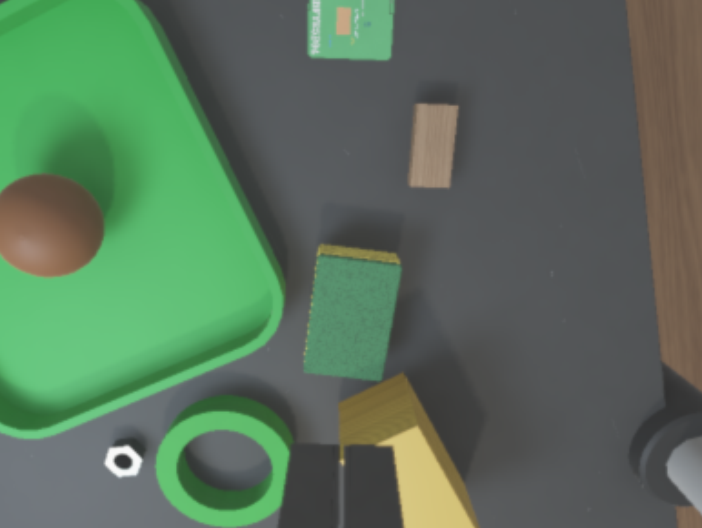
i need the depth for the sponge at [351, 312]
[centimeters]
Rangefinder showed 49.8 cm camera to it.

The stated value is 49.8 cm.

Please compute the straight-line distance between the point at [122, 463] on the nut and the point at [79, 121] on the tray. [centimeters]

I get 34.9 cm.

